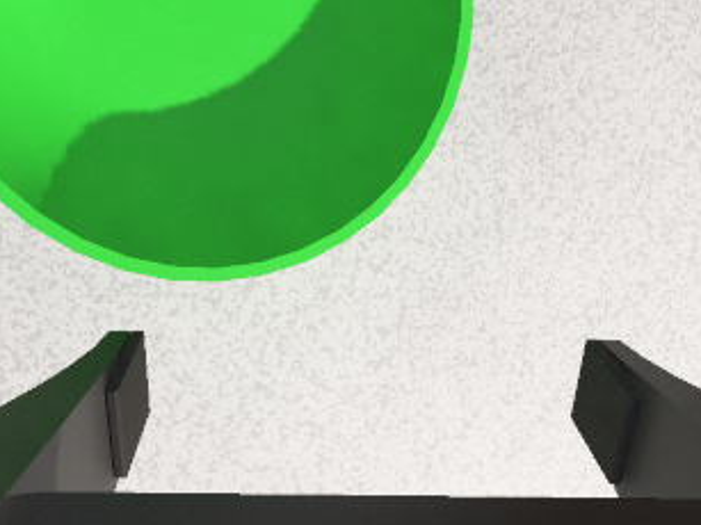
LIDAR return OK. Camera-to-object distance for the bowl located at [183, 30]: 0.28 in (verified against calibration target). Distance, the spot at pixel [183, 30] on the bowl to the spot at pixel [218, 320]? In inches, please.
2.7 in.

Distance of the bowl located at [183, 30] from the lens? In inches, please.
0.28 in can't be right. It looks like about 6.2 in.

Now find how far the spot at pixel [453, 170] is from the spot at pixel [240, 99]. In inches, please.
2.4 in.

